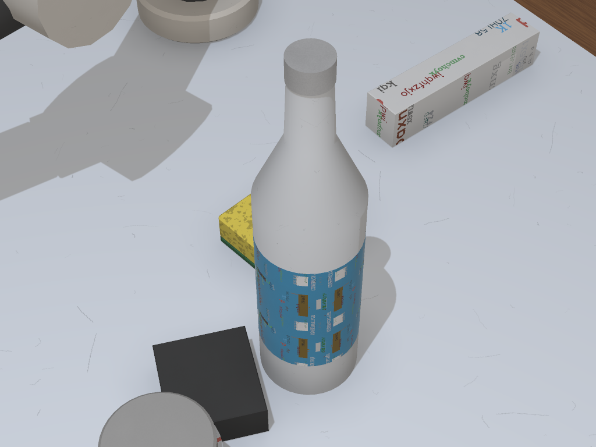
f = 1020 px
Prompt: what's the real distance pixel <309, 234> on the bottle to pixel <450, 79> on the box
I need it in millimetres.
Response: Straight line: 367mm.

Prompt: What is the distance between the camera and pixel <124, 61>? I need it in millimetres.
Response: 1027mm, roughly.

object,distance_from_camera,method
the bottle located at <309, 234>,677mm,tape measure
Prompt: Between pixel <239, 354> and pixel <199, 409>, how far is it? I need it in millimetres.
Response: 116mm

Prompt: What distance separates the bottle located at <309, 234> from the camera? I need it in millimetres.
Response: I'll go with the given 677mm.

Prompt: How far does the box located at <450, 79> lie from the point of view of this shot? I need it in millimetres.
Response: It's 1010mm away.

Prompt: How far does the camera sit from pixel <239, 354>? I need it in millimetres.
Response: Depth: 815mm.

